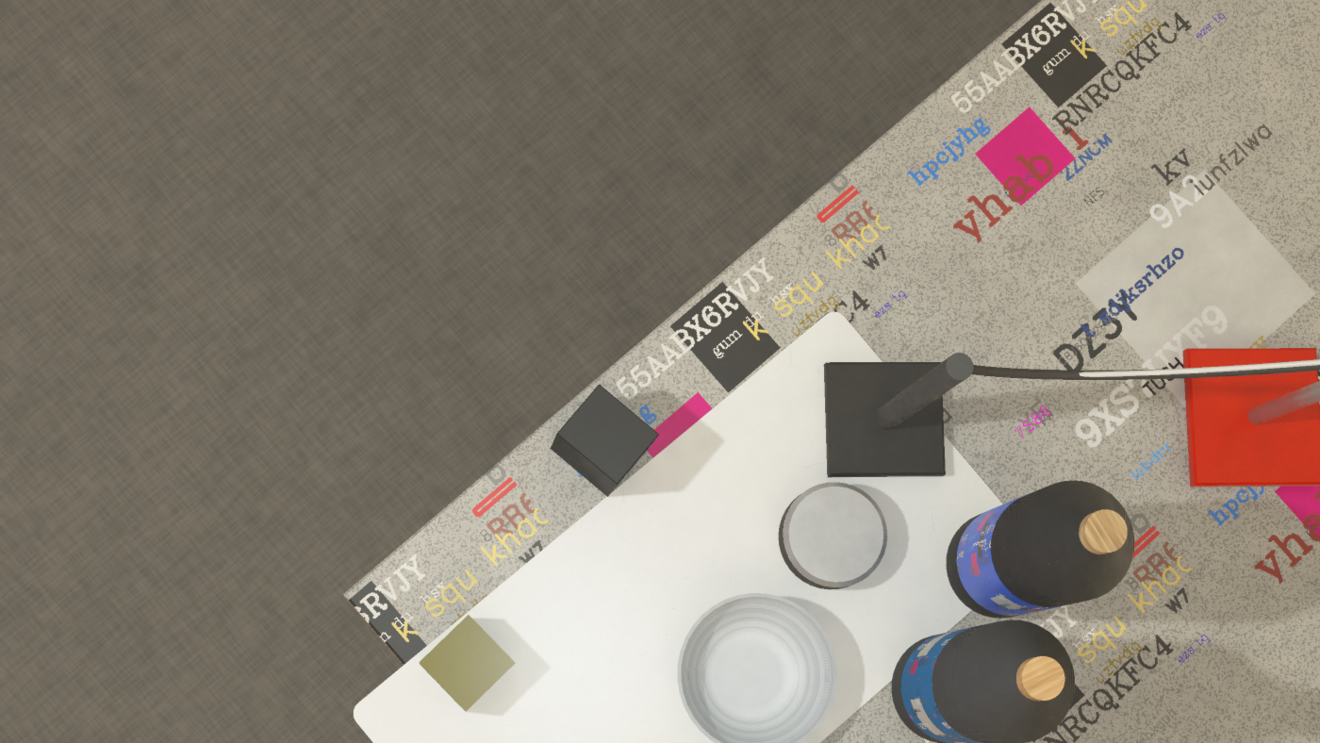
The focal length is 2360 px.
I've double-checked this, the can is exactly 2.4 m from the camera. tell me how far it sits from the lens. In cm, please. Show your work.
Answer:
Distance from the camera = 240.0 cm (given)
There's nothing to calculate: the depth is 240.0 cm.
